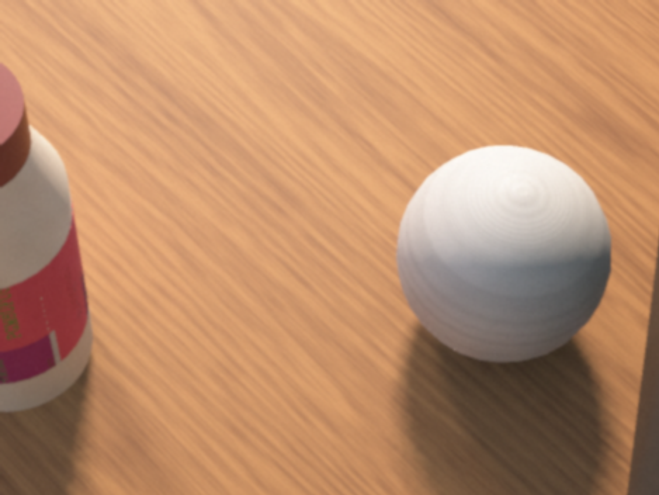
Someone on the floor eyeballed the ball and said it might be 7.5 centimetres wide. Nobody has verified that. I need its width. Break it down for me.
Depth ~ 36.9 cm
Edges: (396, 254), (610, 254)
Size in pixels = 610 - 396 = 214 px
Focal length ~ 1440 px
Actual size = depth * size in pixels / focal length = 36.9 * 214 / 1440 = 5.5 cm
